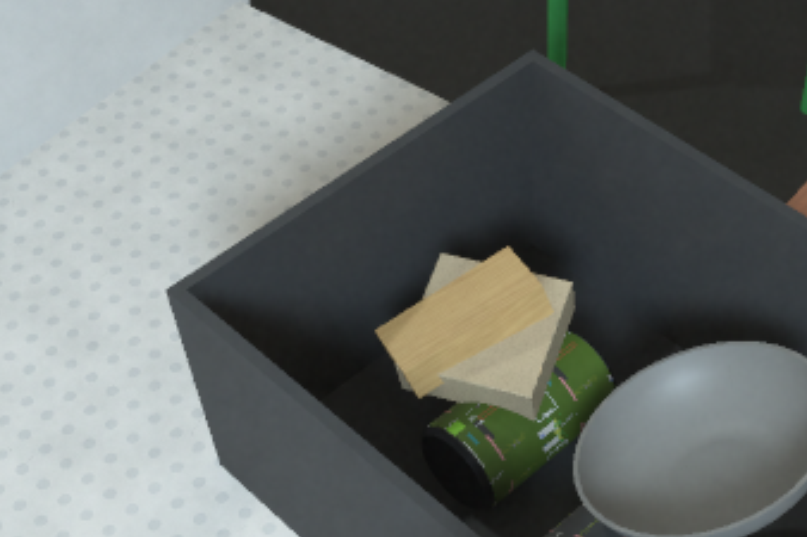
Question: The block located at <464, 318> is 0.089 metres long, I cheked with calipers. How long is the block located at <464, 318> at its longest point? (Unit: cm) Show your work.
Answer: Actual size = 8.9 cm (given)
So the length is 8.9 cm.
